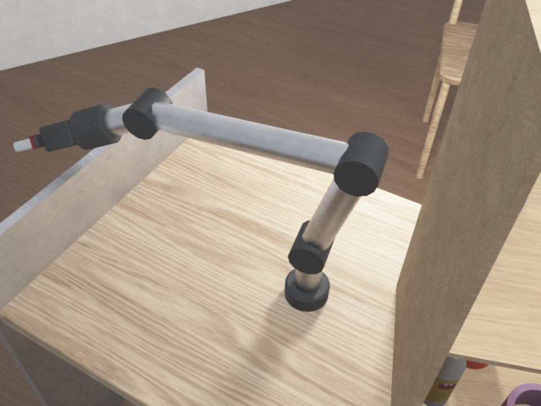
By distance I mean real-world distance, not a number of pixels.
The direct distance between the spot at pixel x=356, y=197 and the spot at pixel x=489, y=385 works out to 14.9 in.
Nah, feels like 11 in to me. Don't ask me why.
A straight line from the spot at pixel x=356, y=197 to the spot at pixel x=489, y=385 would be 14.9 in long.
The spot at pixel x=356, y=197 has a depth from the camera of 28.9 in.
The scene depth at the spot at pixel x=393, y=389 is 32.2 in.
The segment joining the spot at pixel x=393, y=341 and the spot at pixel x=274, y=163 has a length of 18.9 in.
